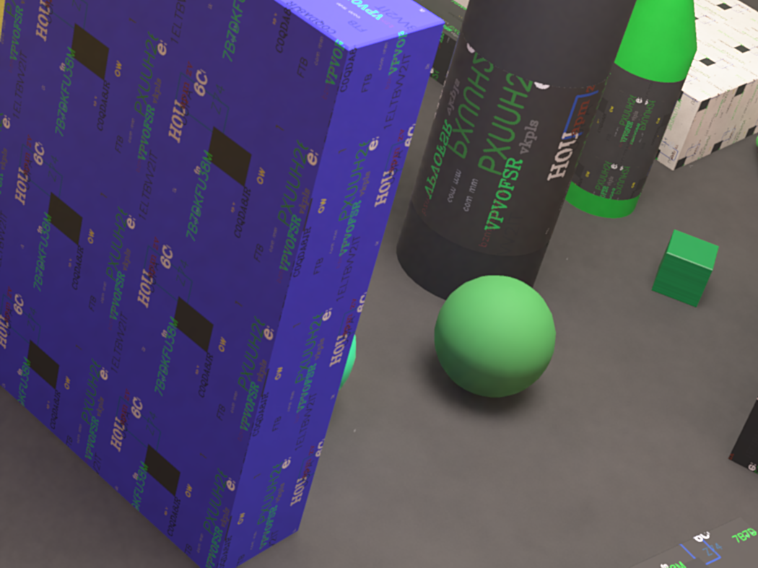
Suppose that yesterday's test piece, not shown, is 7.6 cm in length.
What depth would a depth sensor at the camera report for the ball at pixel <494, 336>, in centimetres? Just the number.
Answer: 84.4
